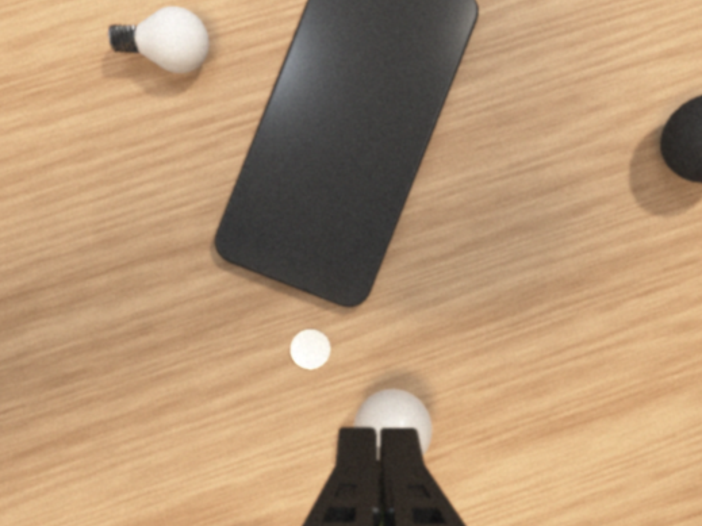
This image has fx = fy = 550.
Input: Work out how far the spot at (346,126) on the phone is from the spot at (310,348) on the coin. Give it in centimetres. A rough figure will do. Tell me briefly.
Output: It's about 10 cm.
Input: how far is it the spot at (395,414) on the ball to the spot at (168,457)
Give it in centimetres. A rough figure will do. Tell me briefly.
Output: Close to 11 cm.
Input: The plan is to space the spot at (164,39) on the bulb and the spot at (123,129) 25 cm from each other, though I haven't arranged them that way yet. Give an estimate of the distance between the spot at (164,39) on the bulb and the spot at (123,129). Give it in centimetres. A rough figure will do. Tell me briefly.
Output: That's roughly 5 cm.
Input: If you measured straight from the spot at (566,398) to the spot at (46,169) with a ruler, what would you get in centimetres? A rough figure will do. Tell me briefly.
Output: Approximately 27 cm.
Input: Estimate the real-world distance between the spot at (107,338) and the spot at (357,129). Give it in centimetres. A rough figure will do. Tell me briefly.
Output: ~15 cm
